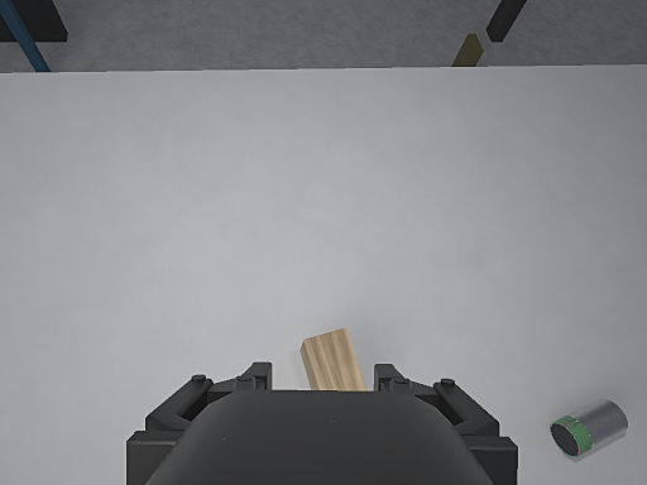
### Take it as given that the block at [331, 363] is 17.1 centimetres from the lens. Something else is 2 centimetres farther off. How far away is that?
19.1 centimetres

